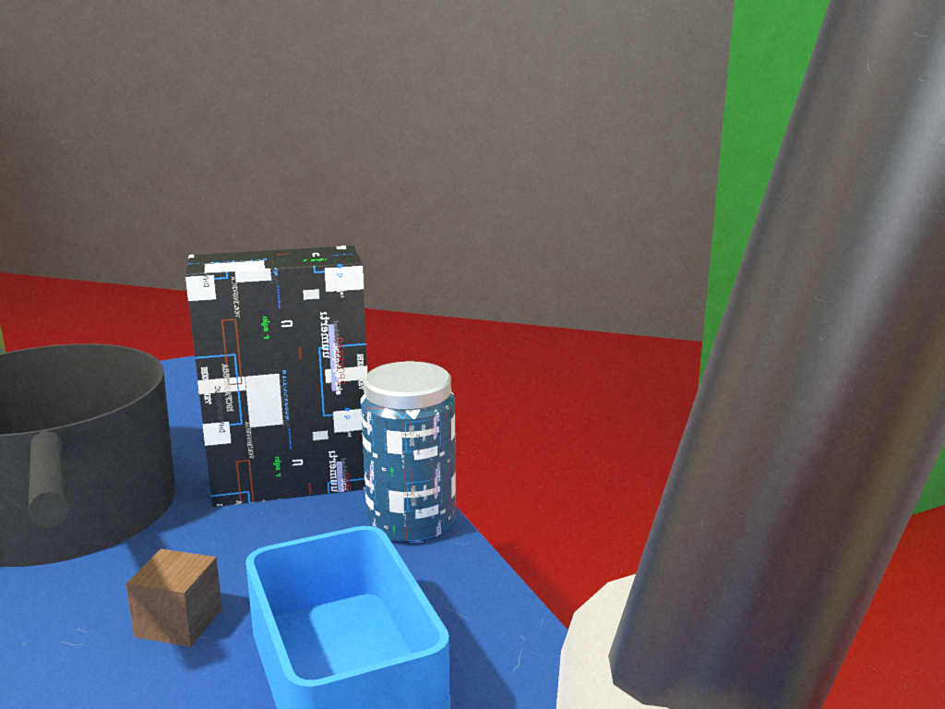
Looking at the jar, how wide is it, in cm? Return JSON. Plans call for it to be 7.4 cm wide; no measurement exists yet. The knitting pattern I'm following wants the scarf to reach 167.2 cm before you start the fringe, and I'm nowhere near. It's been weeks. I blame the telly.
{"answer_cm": 7.2}
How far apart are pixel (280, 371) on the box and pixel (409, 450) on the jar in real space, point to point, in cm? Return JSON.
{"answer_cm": 14.3}
